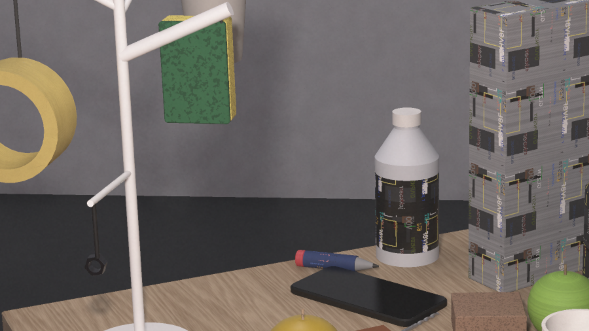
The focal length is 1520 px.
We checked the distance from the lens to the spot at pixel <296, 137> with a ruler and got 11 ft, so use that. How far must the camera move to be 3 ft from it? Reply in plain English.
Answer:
Going by the figure you gave, it's 8 ft.
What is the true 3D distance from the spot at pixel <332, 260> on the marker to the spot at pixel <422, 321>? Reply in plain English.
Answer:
A string stretched from the spot at pixel <332, 260> on the marker to the spot at pixel <422, 321> would measure 0.4 ft.
